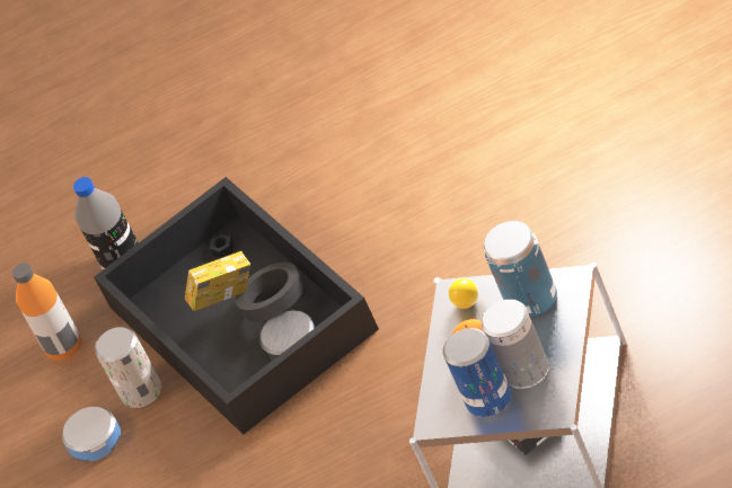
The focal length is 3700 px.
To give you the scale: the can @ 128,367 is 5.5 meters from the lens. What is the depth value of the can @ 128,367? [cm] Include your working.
Depth = 550.0 cm (your figure)
Answer: 550.0 cm
